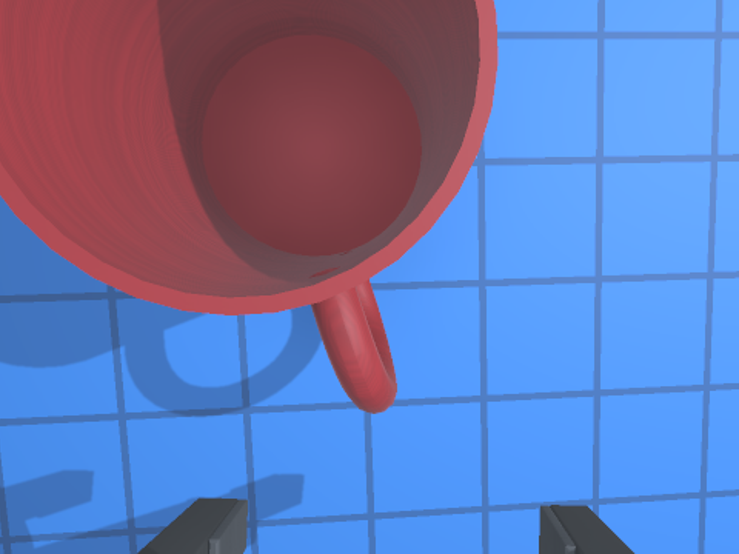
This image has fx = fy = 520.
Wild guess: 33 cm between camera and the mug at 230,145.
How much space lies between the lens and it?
19.5 cm.
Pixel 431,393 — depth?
20.8 cm.
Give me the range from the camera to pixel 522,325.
20.4 cm.
